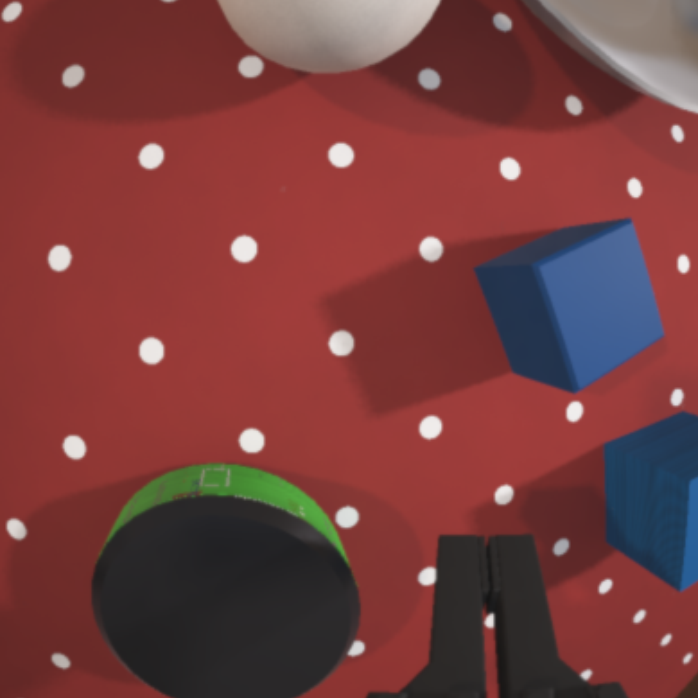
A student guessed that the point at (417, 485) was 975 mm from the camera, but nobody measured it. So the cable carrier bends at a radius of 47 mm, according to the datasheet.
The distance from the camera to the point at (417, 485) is 177 mm.
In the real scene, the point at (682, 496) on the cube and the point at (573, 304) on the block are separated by 86 mm, point to point.
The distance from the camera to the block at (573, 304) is 135 mm.
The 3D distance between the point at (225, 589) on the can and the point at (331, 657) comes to 42 mm.
